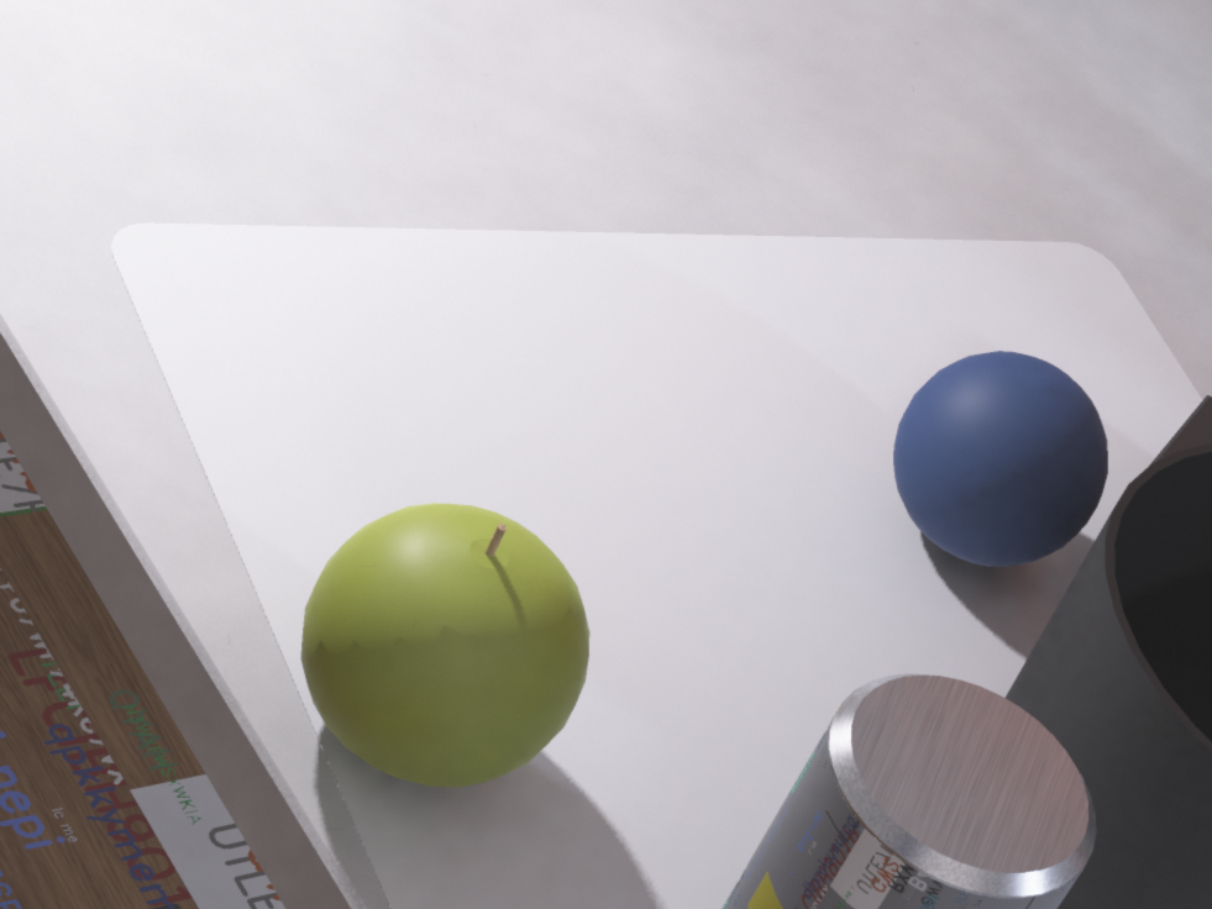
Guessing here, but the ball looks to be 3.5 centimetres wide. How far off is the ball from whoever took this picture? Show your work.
Real size ≈ 6.6 cm
Edges: (925, 534), (1076, 383)
Apparent size = √((1076 - 925)² + (534 - 383)²) = 214 px
Focal length ≈ 3760 px
Depth = focal length · real size / apparent size = 3760 · 6.6 / 214 = 116.0 cm
